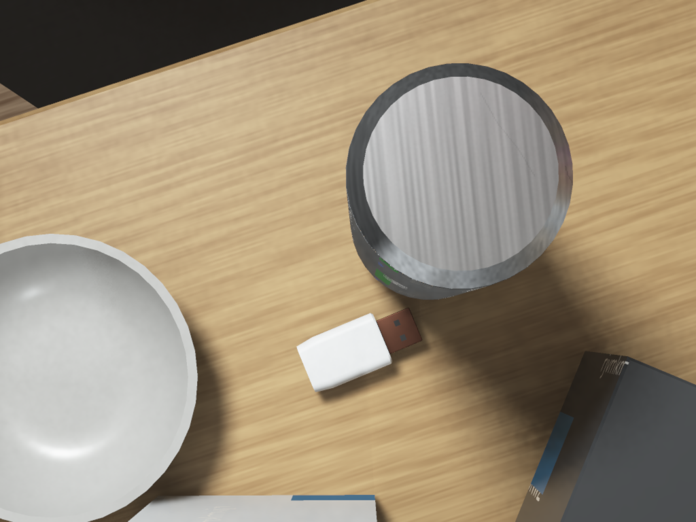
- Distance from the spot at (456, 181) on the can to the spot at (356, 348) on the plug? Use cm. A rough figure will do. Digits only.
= 13
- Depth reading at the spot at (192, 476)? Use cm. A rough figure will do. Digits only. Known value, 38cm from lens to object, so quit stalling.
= 38
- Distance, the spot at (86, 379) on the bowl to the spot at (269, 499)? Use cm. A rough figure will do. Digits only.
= 7
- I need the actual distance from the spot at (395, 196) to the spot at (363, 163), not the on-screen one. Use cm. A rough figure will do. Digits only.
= 1
